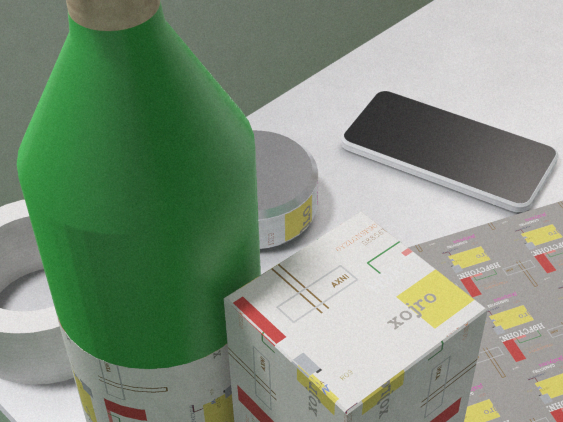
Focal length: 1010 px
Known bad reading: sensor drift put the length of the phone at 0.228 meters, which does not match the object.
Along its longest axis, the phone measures 0.142 meters.
